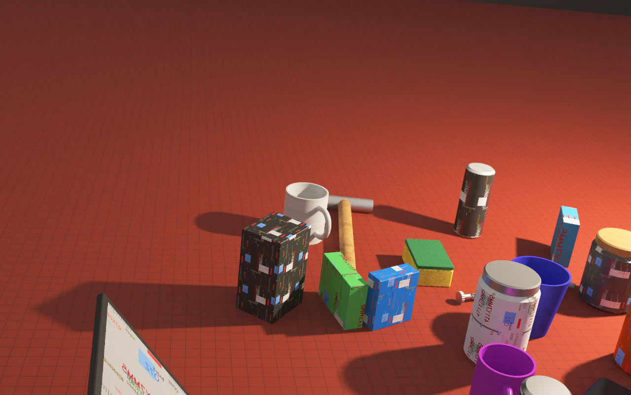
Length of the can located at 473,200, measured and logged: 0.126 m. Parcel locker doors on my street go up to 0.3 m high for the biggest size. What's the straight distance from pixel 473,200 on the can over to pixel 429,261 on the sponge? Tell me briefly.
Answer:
Straight line: 0.188 m.
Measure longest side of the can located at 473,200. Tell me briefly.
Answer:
0.126 m.
